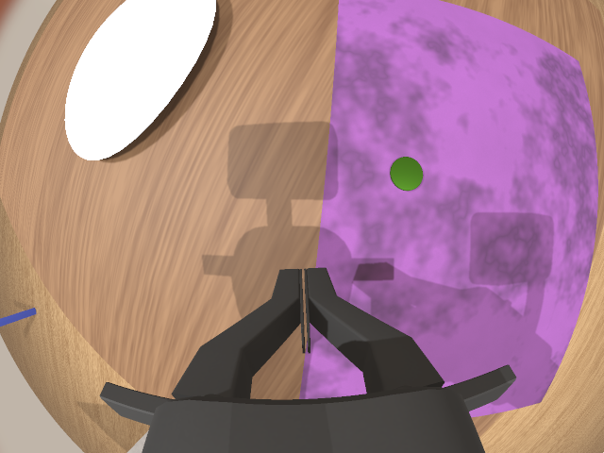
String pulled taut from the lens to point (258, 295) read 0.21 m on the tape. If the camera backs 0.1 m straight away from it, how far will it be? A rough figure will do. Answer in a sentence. It works out to 0.31 m.
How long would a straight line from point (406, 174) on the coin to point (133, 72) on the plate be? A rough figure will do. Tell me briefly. Straight line: 0.32 m.
